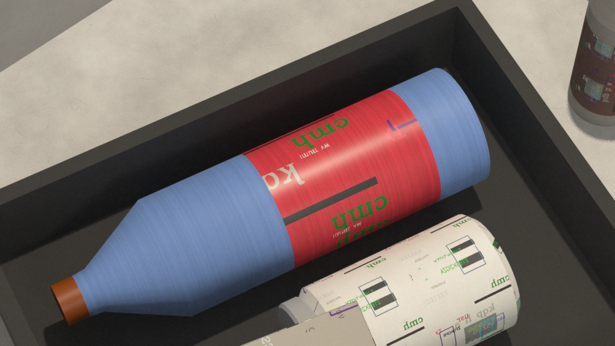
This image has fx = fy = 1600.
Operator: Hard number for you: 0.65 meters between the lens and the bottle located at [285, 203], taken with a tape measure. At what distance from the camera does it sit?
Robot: 0.65 meters
